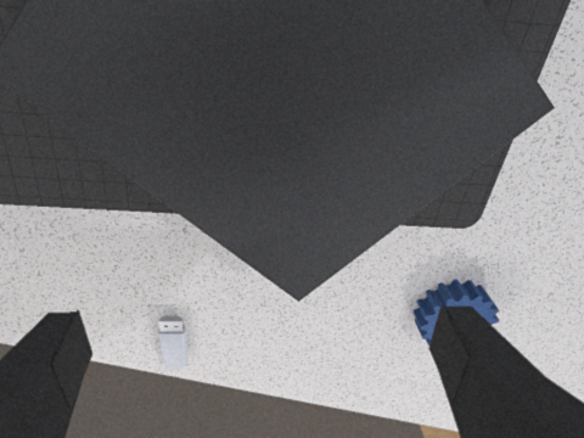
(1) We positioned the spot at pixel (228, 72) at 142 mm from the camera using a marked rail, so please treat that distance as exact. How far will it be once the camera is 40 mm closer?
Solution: 102 mm.
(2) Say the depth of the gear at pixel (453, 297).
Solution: 255 mm.
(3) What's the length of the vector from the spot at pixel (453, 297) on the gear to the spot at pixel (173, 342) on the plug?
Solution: 170 mm.
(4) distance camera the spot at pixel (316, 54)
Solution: 142 mm.
